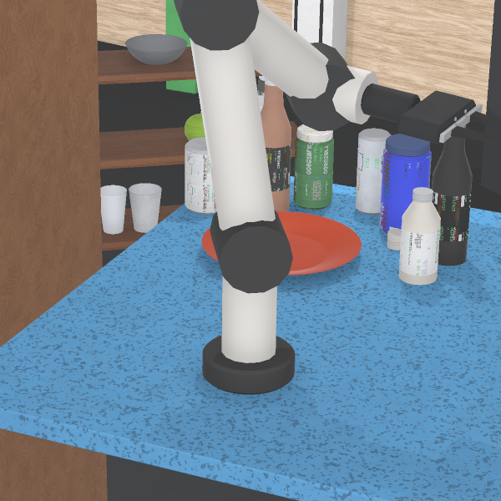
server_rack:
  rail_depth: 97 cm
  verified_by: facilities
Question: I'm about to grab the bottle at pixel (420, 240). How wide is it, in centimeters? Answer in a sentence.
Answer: The span of the bottle at pixel (420, 240) from edge to edge is 6 cm.

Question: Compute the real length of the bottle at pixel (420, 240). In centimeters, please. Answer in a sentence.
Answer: The span of the bottle at pixel (420, 240) along its longest direction is 15 cm.

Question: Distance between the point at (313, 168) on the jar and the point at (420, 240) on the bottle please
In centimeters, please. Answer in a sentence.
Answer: Taking depth into account, the point at (313, 168) on the jar and the point at (420, 240) on the bottle are 32 cm apart.

